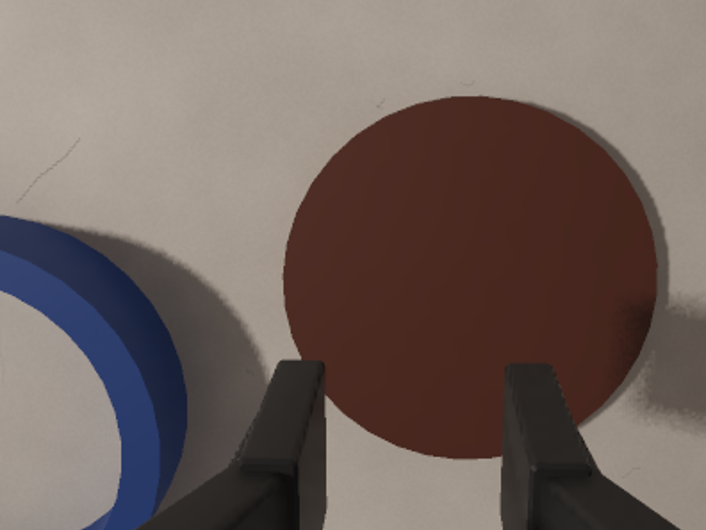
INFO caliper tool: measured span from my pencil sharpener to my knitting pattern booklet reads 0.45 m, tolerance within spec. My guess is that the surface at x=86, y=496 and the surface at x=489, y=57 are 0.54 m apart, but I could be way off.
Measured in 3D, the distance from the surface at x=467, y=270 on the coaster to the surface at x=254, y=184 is 0.053 m.
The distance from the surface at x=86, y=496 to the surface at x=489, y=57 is 0.143 m.
